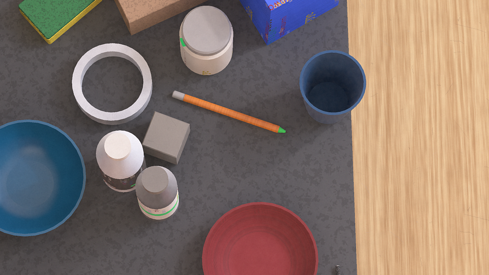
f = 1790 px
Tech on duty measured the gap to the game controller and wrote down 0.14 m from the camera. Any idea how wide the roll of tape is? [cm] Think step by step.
Distance from the camera ≈ 215.5 cm
Opposite edges: (73, 93), (150, 74)
Span in the image = sqrt((150 - 73)^2 + (93 - 74)^2) = 79 px
Real span = distance from the camera * span in the image / focal length = 215.5 * 79 / 1790 = 9.5 cm
